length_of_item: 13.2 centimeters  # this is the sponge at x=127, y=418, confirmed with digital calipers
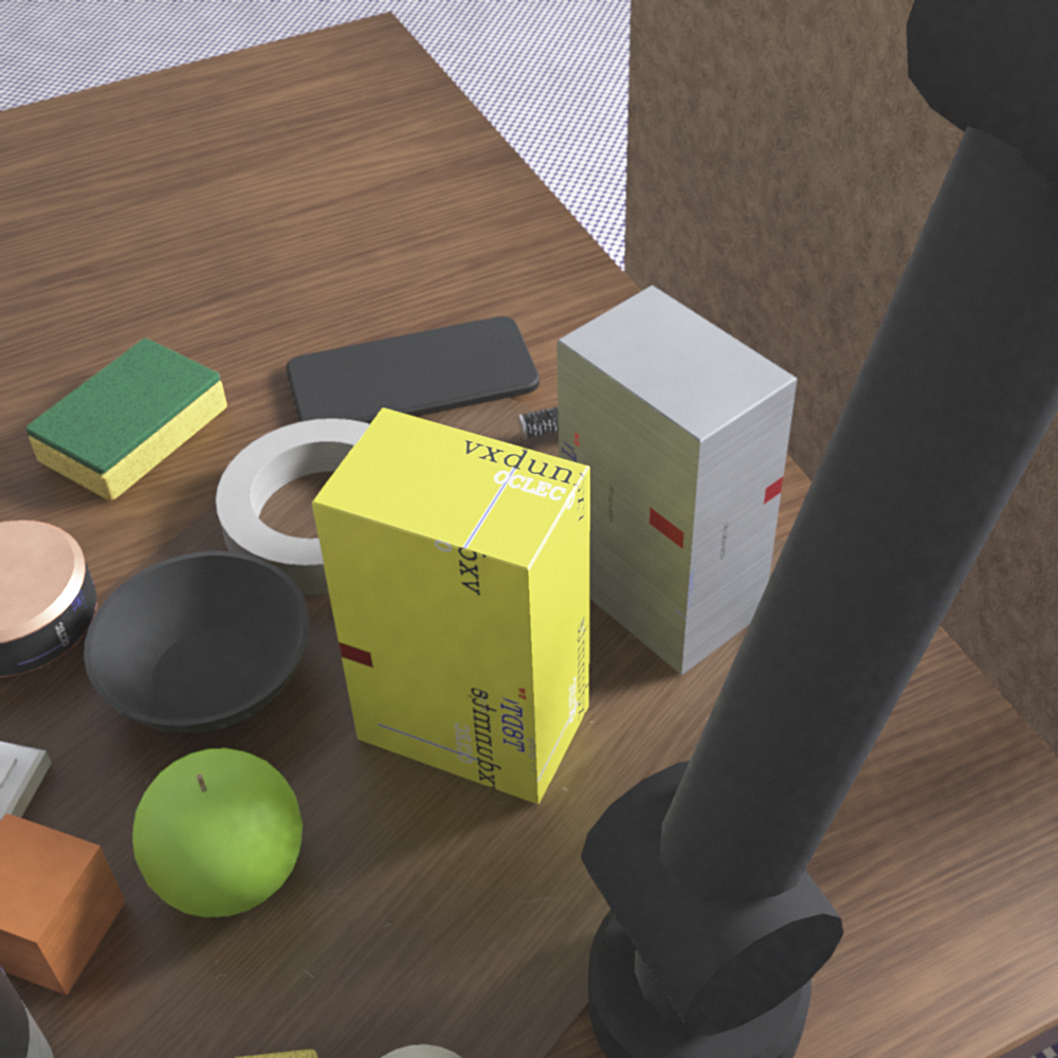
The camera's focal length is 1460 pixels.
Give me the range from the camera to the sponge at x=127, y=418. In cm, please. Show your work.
Real size = 13.2 cm (your figure)
Endpoints: (58, 472), (194, 360)
Size in the image = sqrt((194 - 58)^2 + (472 - 360)^2) = 176 px
Depth = focal length * real size / size in the image = 1460 * 13.2 / 176 = 109.5 cm
